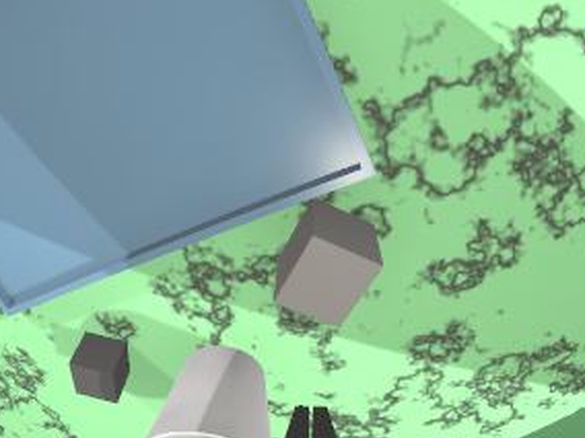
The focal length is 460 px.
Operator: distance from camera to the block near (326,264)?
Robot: 20.4 centimeters or so.
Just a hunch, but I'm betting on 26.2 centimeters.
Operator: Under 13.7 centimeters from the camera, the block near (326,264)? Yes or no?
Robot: No
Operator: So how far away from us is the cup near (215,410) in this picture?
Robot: About 22.9 centimeters.
